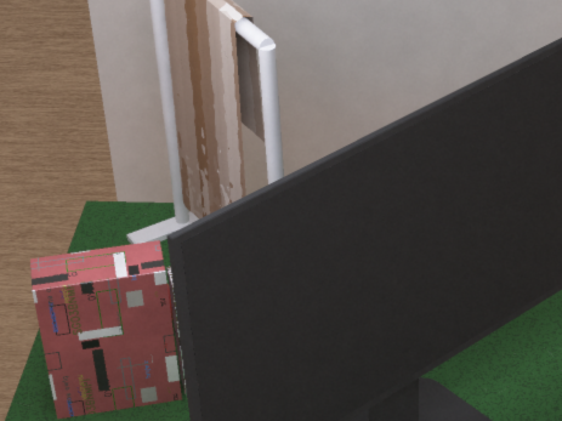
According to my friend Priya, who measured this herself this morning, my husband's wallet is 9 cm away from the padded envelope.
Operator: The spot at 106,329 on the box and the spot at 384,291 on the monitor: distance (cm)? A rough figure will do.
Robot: 37 cm.
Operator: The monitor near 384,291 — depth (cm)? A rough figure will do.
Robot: 160 cm.
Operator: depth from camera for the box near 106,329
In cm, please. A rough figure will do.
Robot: 179 cm.
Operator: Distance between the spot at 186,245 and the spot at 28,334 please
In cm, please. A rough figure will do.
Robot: 191 cm.
